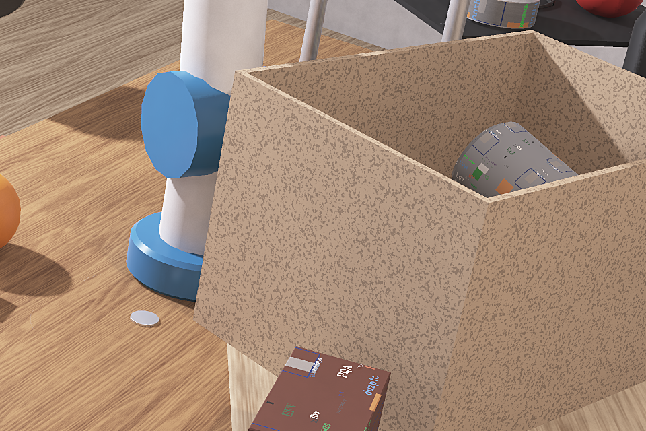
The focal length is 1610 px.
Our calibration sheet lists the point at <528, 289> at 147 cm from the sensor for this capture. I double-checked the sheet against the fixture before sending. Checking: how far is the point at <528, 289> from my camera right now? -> 147 cm.
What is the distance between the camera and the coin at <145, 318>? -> About 164 cm.
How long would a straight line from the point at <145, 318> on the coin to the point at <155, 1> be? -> About 475 cm.
